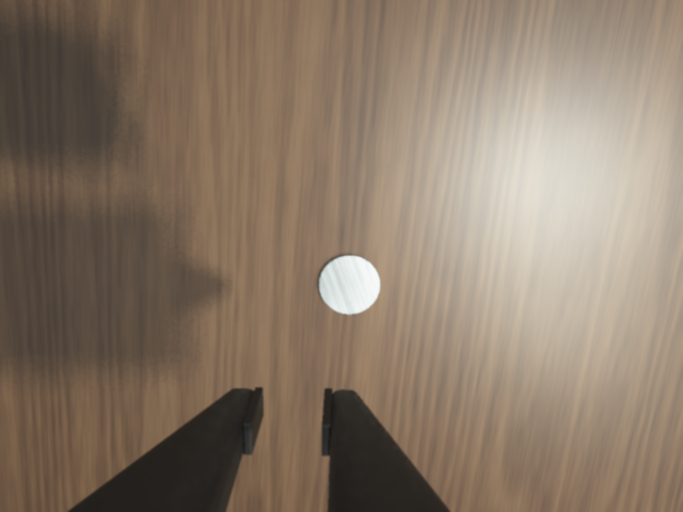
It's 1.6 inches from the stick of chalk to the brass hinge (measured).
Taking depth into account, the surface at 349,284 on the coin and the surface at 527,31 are 5 inches apart.
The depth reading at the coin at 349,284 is 8 inches.
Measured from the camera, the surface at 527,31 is 7 inches away.
